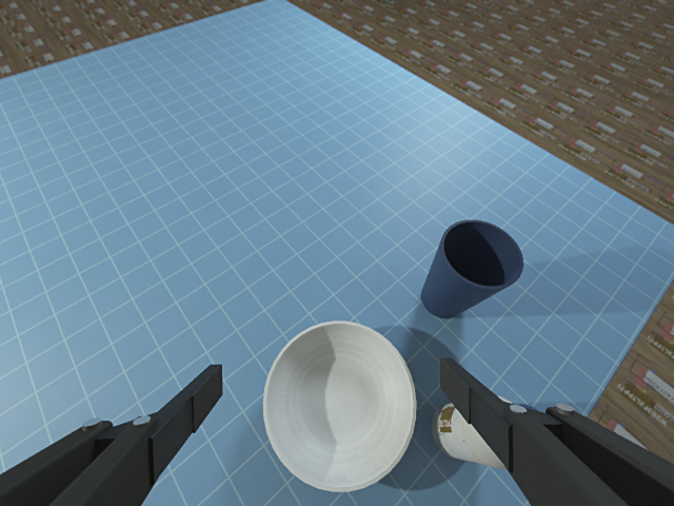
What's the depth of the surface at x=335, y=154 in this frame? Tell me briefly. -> The surface at x=335, y=154 sits about 51 cm away.
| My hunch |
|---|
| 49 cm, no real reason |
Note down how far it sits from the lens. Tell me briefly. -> The camera is 51 cm from the surface at x=335, y=154.
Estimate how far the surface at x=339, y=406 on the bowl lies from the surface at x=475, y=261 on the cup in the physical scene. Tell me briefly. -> Somewhere around 22 cm.
